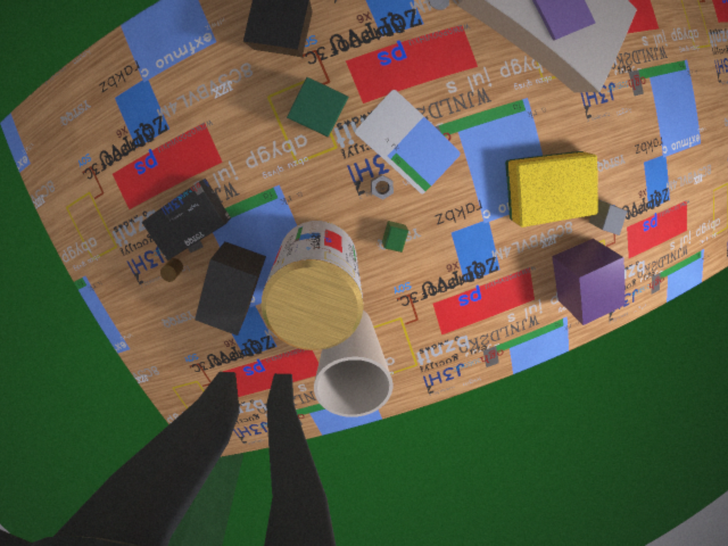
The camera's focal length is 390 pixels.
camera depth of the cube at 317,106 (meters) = 0.289
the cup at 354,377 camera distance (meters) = 0.369
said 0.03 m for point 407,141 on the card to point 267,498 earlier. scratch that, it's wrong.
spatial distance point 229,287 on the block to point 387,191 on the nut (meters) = 0.165
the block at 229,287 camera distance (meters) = 0.33
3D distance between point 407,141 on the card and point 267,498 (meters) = 2.006
